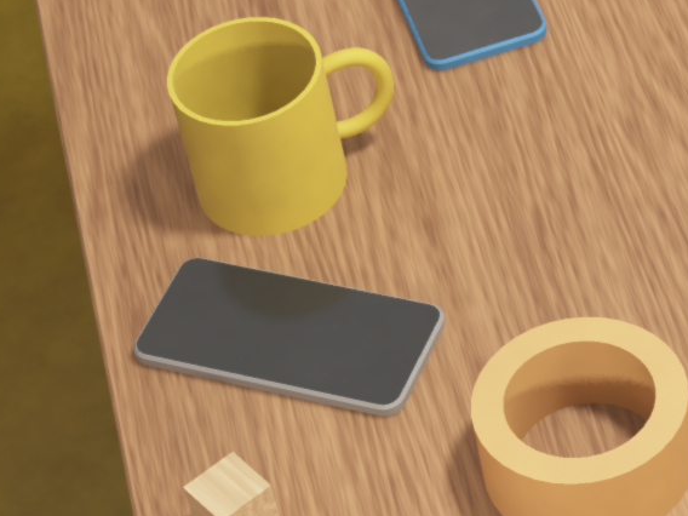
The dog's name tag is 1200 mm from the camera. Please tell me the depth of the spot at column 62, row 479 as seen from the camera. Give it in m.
about 2.82 metres

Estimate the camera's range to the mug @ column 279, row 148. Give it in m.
about 1.64 metres

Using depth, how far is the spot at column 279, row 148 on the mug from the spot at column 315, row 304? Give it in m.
about 0.09 metres

